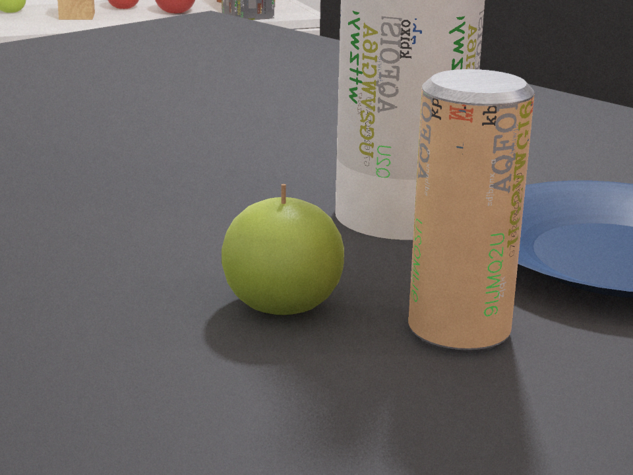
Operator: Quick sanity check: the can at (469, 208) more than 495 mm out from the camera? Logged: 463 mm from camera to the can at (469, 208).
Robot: no
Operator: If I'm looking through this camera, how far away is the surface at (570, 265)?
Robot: 579 mm
